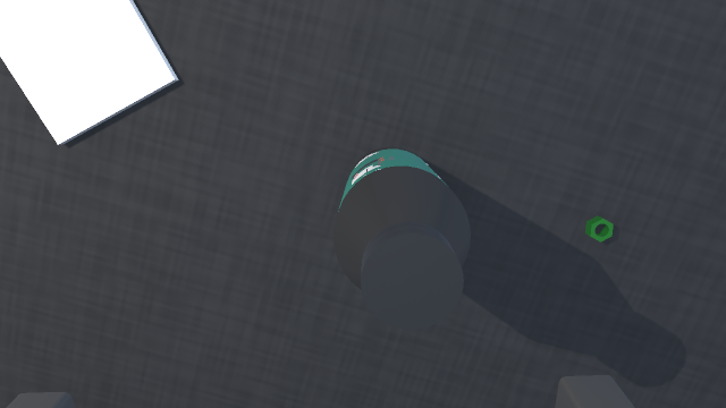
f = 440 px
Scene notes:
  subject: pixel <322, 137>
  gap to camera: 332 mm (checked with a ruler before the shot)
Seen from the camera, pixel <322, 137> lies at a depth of 332 mm.
